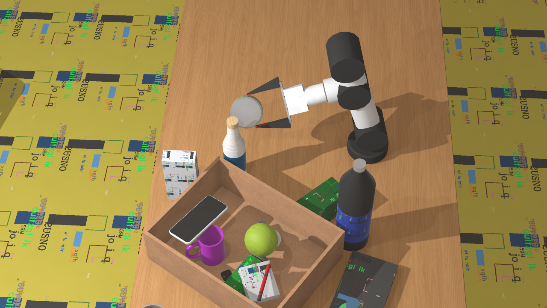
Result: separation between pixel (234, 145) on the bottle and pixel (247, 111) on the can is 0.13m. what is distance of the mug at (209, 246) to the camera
3.03m
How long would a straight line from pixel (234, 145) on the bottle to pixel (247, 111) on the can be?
0.13m
